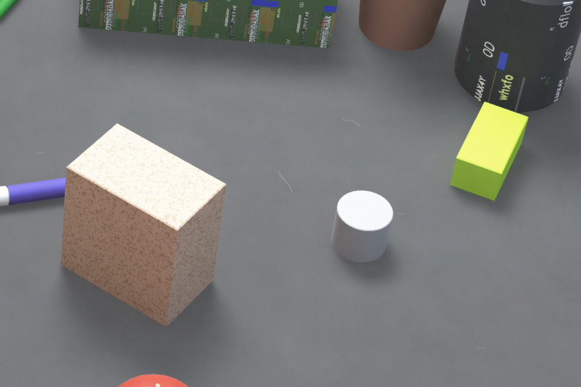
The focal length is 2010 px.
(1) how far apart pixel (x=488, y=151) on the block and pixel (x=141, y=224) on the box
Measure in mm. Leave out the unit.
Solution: 273
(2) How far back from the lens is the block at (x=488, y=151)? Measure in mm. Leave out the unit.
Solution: 1349
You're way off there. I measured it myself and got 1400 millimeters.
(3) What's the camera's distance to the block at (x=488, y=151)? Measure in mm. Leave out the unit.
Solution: 1400
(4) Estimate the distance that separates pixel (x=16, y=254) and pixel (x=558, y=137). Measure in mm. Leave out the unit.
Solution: 408
